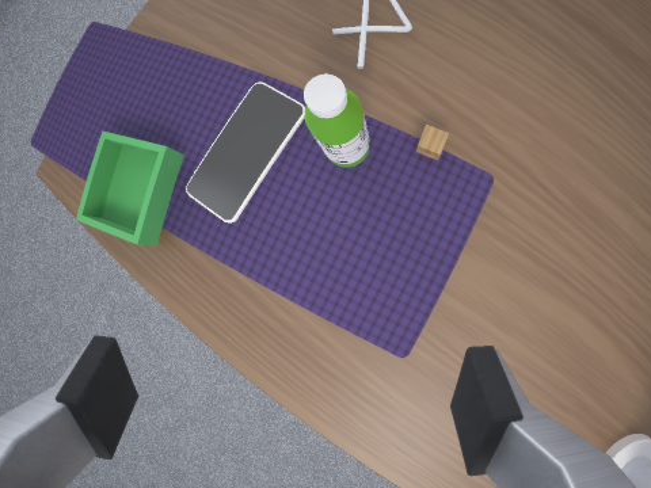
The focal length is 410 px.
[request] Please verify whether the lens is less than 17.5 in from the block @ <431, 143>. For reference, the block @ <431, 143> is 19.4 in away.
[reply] No.
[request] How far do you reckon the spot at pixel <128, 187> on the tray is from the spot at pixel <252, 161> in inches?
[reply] 8.5
